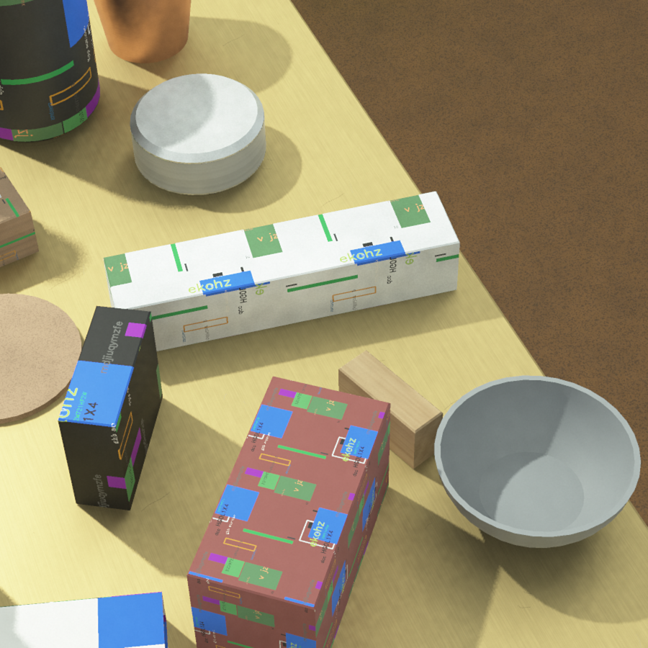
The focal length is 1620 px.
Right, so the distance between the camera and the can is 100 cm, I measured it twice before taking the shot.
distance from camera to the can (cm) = 100
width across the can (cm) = 8.3
